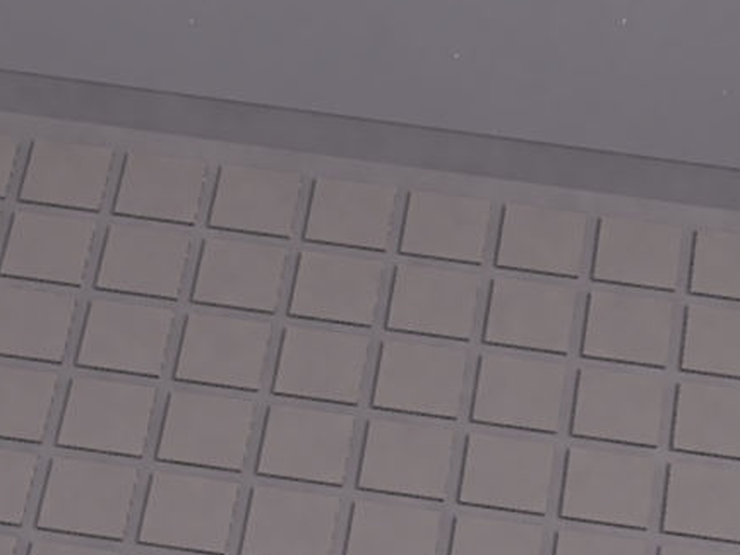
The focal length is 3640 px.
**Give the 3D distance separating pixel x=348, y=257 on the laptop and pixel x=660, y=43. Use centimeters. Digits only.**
7.4

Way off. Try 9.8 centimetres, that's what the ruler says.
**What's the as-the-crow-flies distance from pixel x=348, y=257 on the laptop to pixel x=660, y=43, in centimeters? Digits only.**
9.8

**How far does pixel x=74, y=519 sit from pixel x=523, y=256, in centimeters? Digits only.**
14.2

